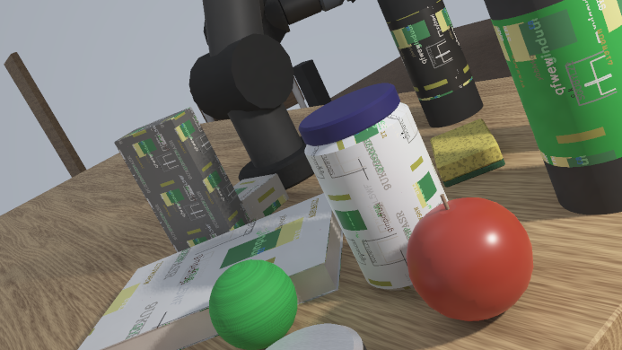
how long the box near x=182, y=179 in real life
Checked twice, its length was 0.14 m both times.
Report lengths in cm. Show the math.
Physical size ≈ 14.0 cm (given)
There's nothing to calculate: the length is 14.0 cm.
